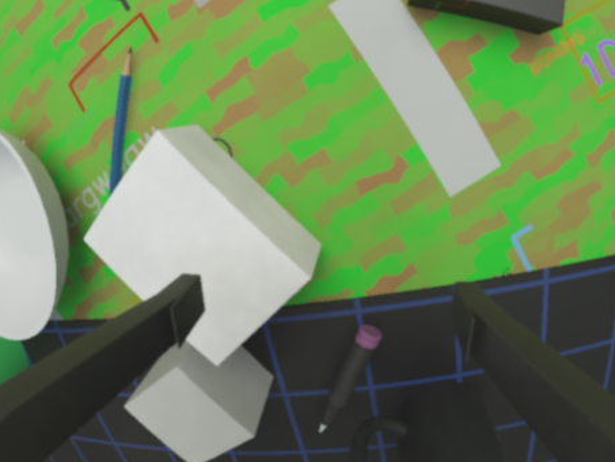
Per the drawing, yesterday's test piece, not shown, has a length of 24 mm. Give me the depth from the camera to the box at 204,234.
Relative to the camera, the box at 204,234 sits at a depth of 188 mm.
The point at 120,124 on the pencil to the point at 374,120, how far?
Measured in 3D, the distance from the point at 120,124 on the pencil to the point at 374,120 is 150 mm.
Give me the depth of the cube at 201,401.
Measured from the camera, the cube at 201,401 is 209 mm away.
